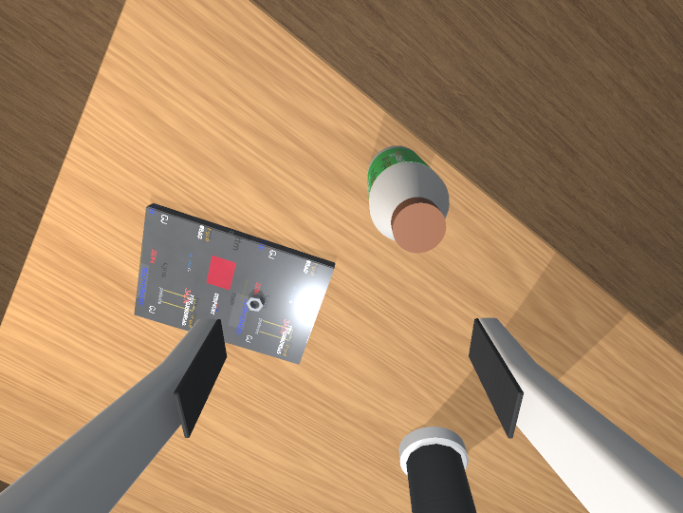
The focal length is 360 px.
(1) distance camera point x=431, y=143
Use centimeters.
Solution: 119.2 centimeters from the camera.
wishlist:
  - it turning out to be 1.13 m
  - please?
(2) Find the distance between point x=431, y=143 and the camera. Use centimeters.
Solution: I'd estimate 119.2 centimeters.
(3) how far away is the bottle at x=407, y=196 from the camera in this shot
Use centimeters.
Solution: The camera is 21.6 centimeters from the bottle at x=407, y=196.
